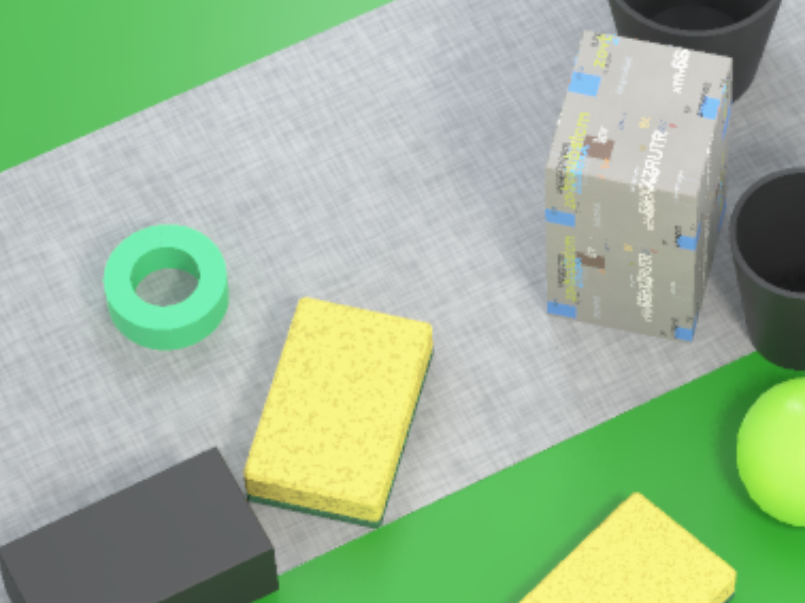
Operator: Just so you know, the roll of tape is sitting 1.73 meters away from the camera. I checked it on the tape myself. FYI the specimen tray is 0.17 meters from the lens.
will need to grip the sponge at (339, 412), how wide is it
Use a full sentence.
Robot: Measured across, the sponge at (339, 412) comes to 0.06 meters.
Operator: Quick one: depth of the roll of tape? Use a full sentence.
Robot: The camera is separated from the roll of tape by 1.73 meters.
